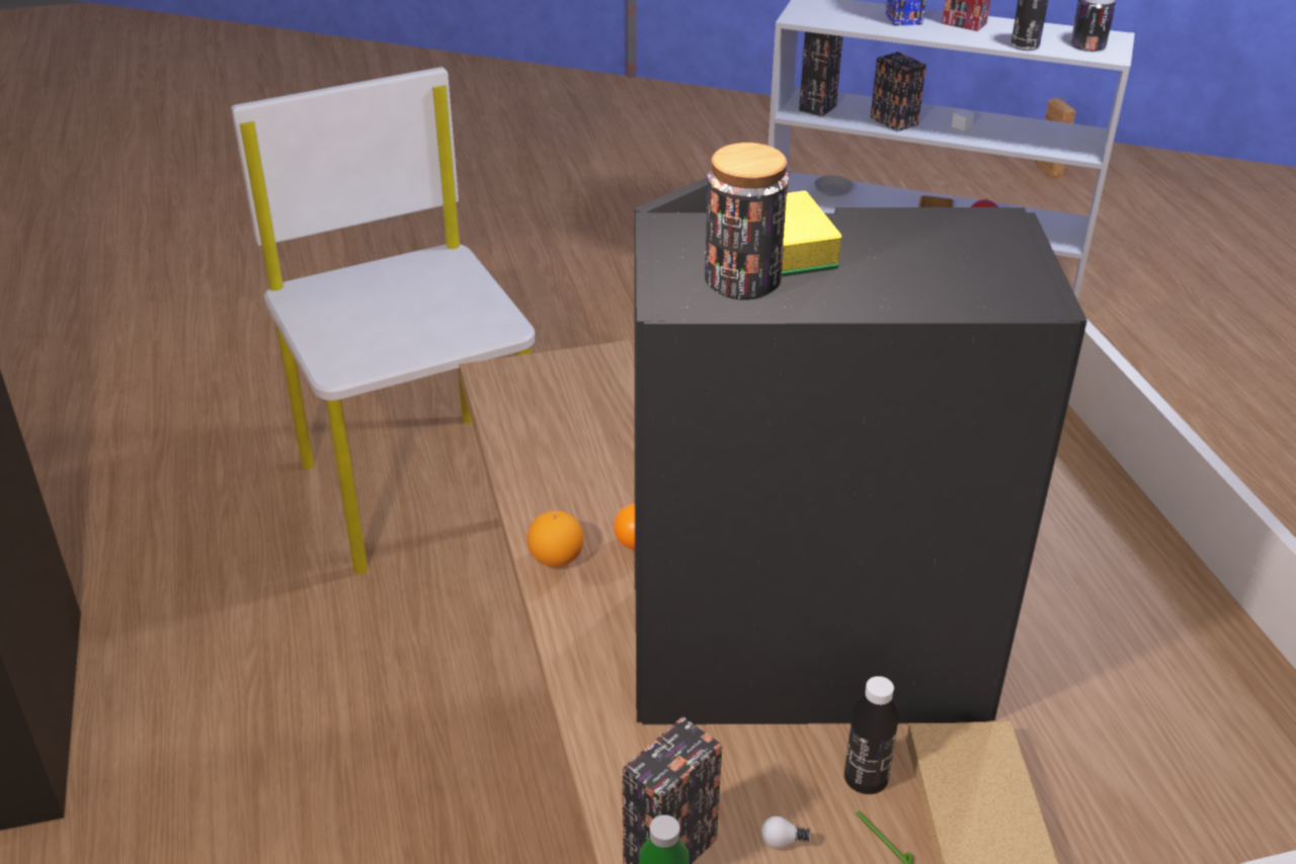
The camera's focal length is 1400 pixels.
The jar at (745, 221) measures 0.08 meters across.
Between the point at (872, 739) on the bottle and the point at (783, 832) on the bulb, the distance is 0.15 meters.
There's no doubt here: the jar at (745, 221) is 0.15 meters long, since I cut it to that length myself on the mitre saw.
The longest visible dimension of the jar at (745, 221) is 0.15 meters.
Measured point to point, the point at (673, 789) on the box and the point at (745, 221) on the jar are 0.58 meters apart.
